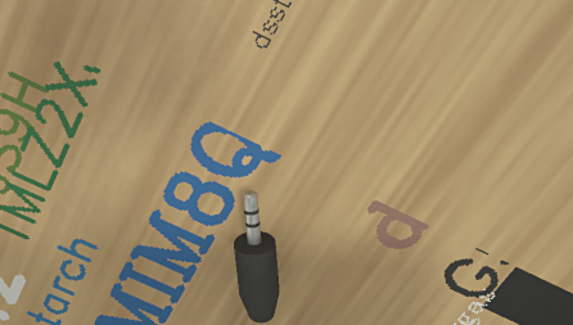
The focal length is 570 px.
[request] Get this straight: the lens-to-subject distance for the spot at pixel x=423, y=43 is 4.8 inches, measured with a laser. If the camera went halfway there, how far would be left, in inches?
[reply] 2.4
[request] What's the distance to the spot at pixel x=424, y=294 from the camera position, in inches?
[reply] 5.9
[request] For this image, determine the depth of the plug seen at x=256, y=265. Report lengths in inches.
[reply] 5.2
